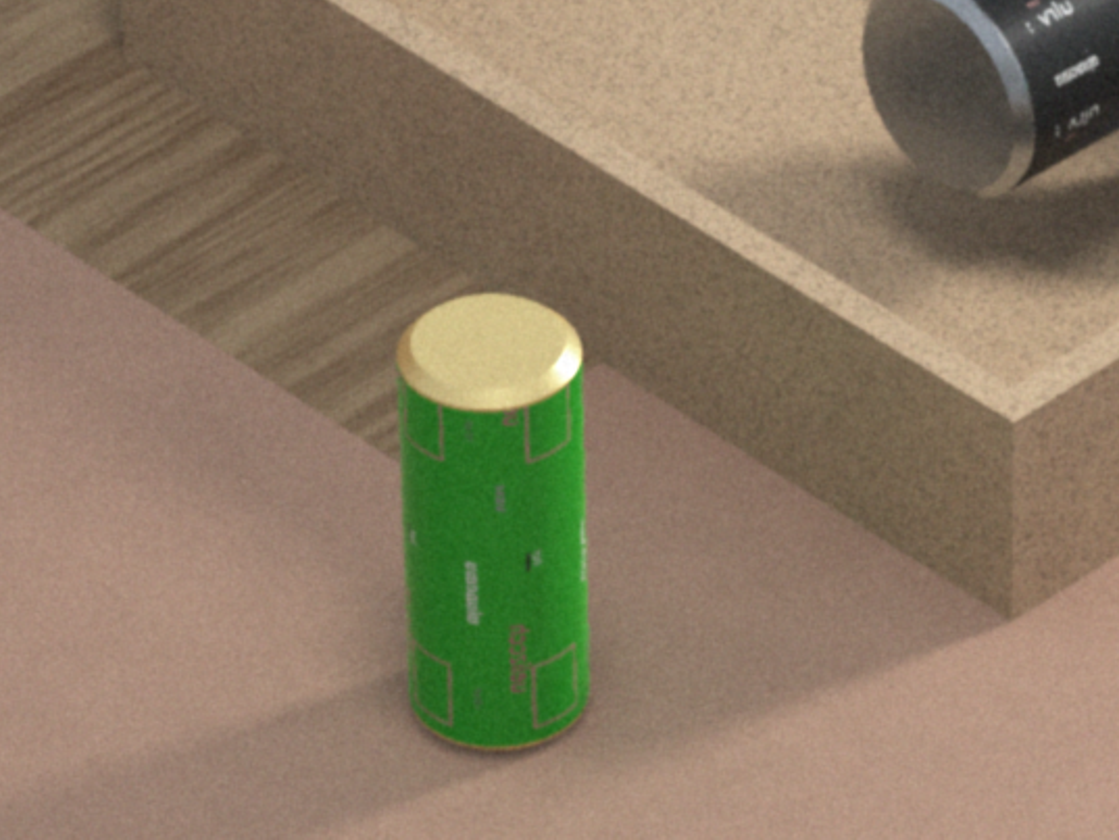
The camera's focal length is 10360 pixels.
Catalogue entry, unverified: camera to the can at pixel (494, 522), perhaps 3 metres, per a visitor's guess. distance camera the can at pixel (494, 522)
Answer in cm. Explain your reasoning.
Actual size ≈ 14.0 cm
Endpoints: (486, 294), (503, 750)
Size in pixels = sqrt((503 - 486)^2 + (750 - 294)^2) = 456 px
Distance from the camera = focal length * actual size / size in pixels = 10360 * 14.0 / 456 = 318.1 cm
